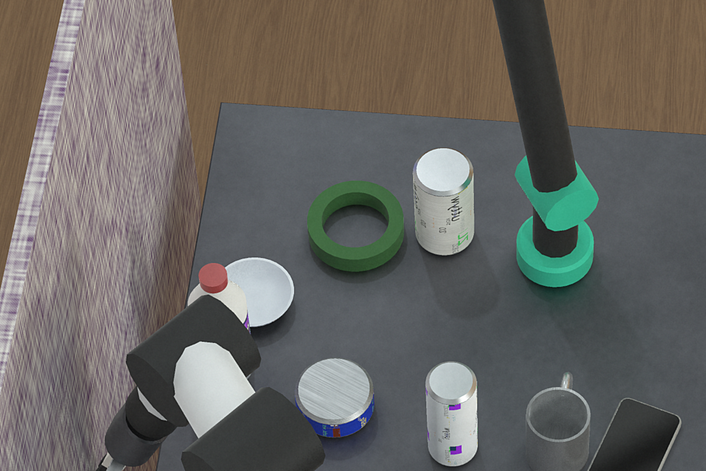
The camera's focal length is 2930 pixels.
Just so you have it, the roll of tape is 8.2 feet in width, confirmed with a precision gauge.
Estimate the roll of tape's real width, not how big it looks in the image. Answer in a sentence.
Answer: About 0.4 feet, going by the photo. Is 8.2 feet a typo?
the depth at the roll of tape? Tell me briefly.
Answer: 10.9 feet.
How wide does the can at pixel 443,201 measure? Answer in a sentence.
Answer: It's about 0.2 feet across.
